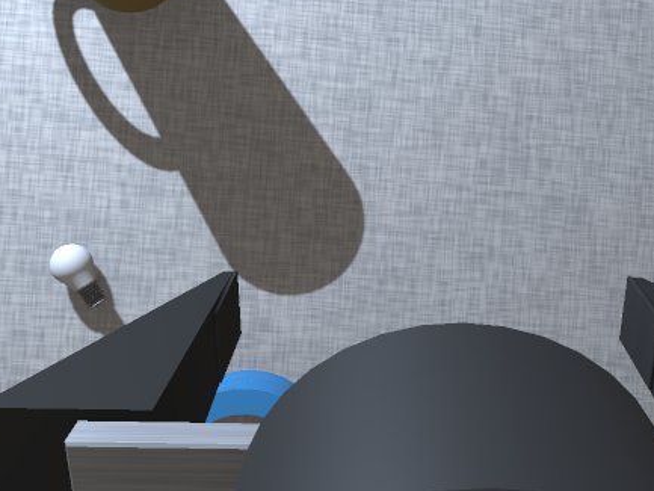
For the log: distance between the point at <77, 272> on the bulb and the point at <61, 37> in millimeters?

approximately 149 millimetres

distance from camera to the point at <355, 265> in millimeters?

approximately 475 millimetres

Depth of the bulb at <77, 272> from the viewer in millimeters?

approximately 448 millimetres

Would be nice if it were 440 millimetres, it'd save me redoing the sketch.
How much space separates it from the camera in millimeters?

approximately 448 millimetres

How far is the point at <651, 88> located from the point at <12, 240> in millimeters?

approximately 431 millimetres

